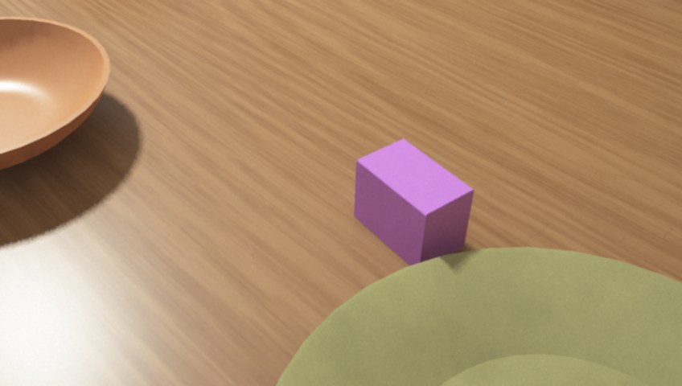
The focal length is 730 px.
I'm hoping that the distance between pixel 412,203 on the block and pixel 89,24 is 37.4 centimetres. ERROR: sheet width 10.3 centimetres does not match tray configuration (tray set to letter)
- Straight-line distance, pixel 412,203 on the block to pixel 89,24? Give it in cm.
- Estimated: 30.5 centimetres.
